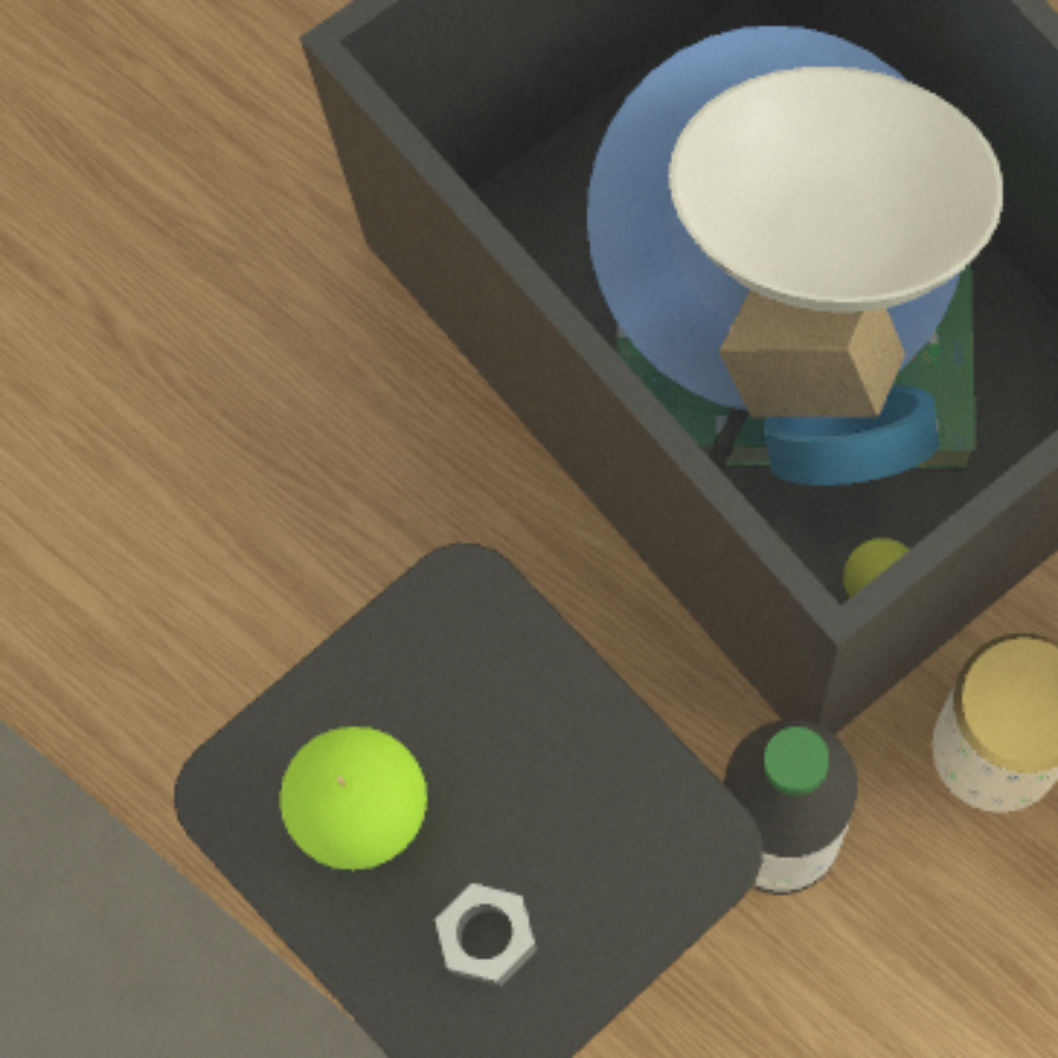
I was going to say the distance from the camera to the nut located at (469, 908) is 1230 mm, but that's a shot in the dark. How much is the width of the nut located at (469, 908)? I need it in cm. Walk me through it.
Depth ~ 93.0 cm
Endpoints: (448, 969), (521, 902)
Size in pixels = sqrt((521 - 448)**2 + (969 - 902)**2) = 99 px
Focal length ~ 2130 px
True size = depth * size in pixels / focal length = 93.0 * 99 / 2130 = 4.3 cm
